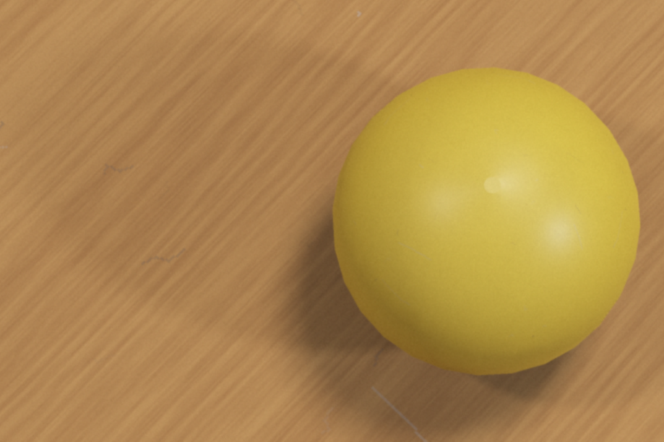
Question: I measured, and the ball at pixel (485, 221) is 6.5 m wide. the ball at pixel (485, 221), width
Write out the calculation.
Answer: 6.5 m can't be right, so I'll go by the picture.
Depth ≈ 51.7 cm
Endpoints: (352, 295), (619, 147)
Apparent size = √((619 − 352)² + (295 − 147)²) = 305 px
Focal length ≈ 2430 px
True size = depth × apparent size ÷ focal length = 51.7 × 305 ÷ 2430 = 6.5 cm
